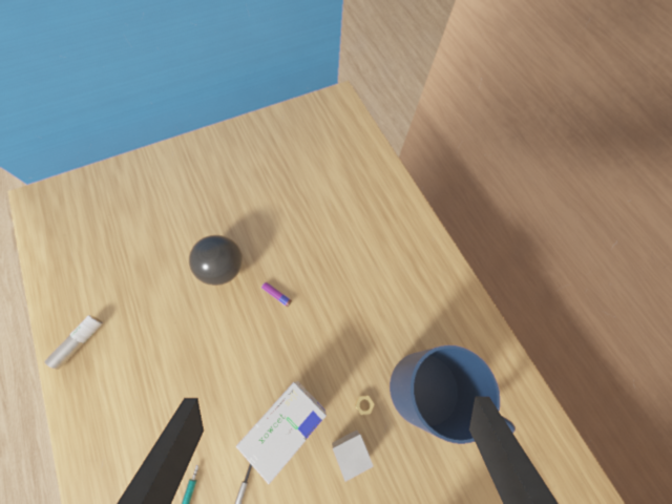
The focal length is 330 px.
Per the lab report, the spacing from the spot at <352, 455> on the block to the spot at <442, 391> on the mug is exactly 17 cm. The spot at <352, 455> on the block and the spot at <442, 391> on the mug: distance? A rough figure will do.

17 cm

